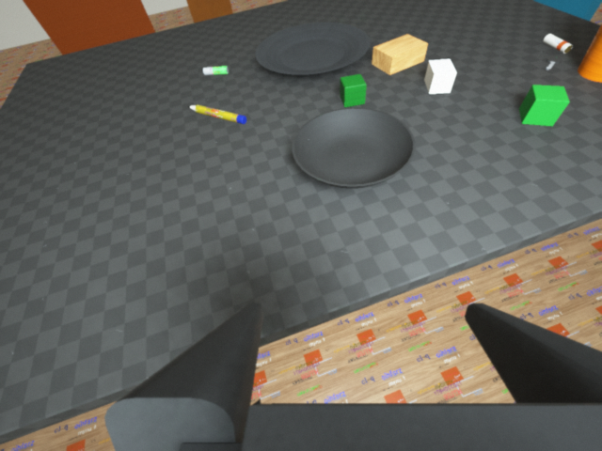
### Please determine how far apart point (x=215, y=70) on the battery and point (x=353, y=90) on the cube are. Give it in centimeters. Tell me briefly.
I'd say 30.8 centimeters.

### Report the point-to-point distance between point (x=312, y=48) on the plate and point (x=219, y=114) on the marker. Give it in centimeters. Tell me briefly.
It comes to 28.3 centimeters.

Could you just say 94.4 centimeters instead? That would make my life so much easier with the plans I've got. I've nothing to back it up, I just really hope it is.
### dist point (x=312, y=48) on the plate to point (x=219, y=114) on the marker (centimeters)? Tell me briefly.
The distance is about 28.3 centimeters.

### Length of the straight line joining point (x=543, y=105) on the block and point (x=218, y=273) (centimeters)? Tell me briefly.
That's roughly 47.7 centimeters.

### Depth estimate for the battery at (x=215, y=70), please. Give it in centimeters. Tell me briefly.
Estimated at 58.7 centimeters.

